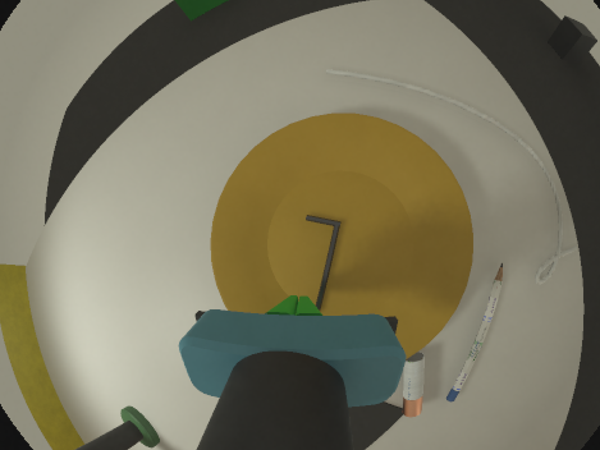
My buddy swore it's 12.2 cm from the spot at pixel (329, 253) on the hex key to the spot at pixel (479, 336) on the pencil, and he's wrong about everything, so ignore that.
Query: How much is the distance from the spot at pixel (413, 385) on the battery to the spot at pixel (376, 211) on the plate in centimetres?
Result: A straight line from the spot at pixel (413, 385) on the battery to the spot at pixel (376, 211) on the plate would be 15.2 centimetres long.
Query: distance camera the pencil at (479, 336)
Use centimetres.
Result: The pencil at (479, 336) has a depth from the camera of 13.4 centimetres.
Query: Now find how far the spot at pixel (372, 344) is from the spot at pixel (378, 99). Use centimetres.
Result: Taking depth into account, the spot at pixel (378, 99) and the spot at pixel (372, 344) are 20.7 centimetres apart.
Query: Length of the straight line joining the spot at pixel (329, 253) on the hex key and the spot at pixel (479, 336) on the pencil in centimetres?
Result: In the real scene, the spot at pixel (329, 253) on the hex key and the spot at pixel (479, 336) on the pencil are separated by 15.9 centimetres, point to point.
